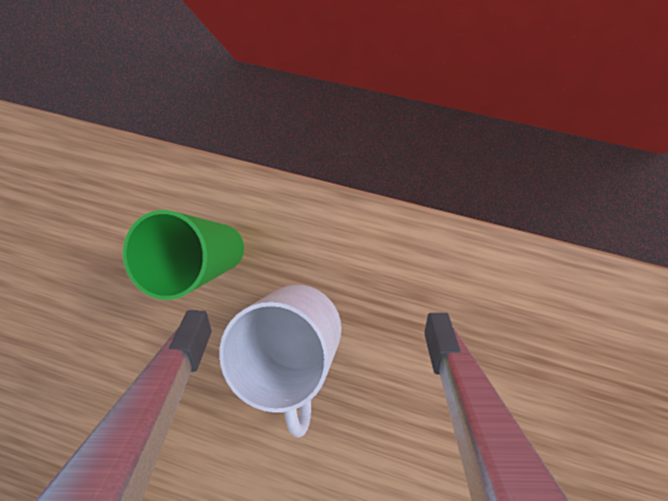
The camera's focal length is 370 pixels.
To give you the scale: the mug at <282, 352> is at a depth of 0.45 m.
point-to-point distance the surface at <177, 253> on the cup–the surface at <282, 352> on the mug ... 0.17 m.
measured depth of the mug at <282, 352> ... 0.45 m.
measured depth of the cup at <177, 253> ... 0.41 m.
